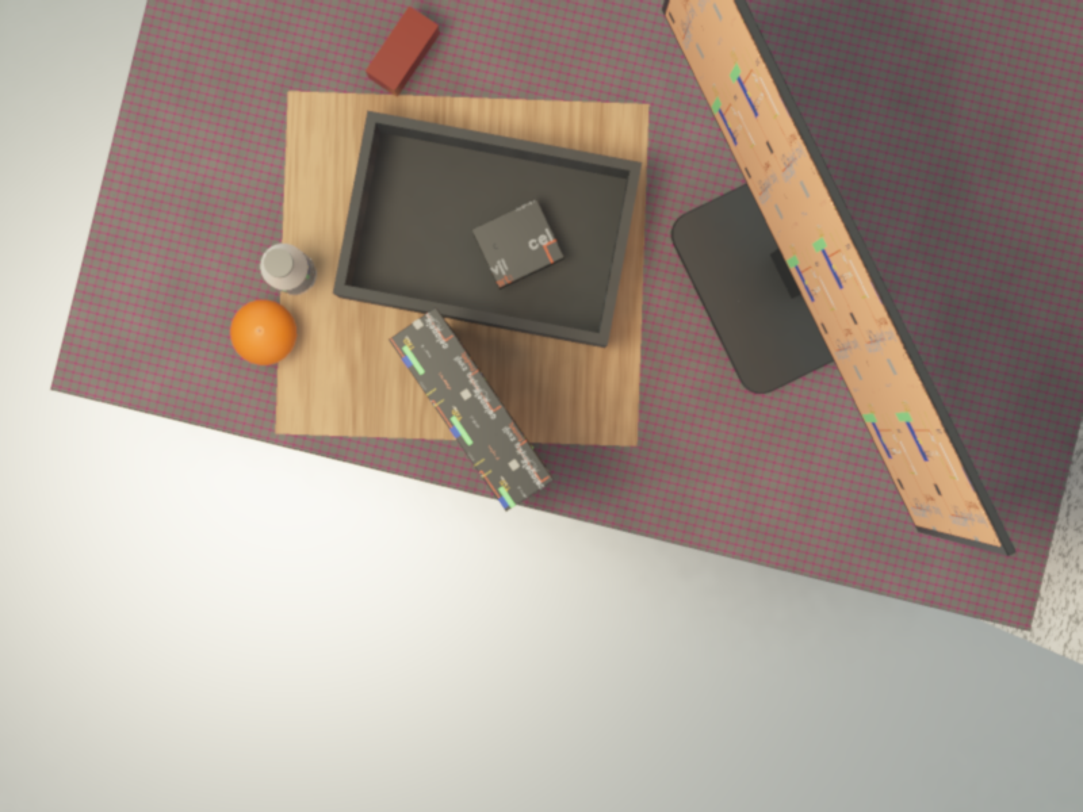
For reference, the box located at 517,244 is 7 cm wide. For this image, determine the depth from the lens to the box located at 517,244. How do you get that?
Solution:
Physical size = 7.0 cm (as stated)
Opposite edges: (485, 259), (550, 229)
Apparent size = sqrt((550 - 485)**2 + (259 - 229)**2) = 72 px
Focal length ~ 1910 px
Distance from the camera = focal length * physical size / apparent size = 1910 * 7.0 / 72 = 185.7 cm
